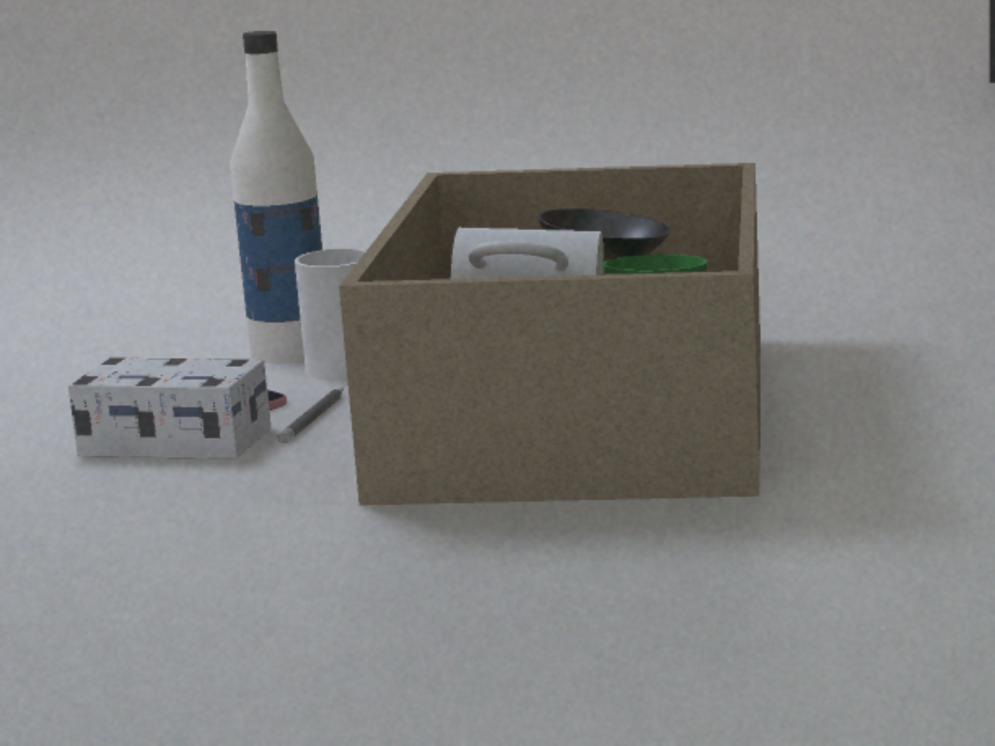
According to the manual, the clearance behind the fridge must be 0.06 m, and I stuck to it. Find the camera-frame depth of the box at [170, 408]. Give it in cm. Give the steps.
True size ≈ 15.4 cm
Opposite edges: (72, 408), (267, 408)
Size in pixels = 267 - 72 = 195 px
Focal length ≈ 2010 px
Depth = focal length · true size / size in pixels = 2010 · 15.4 / 195 = 158.7 cm
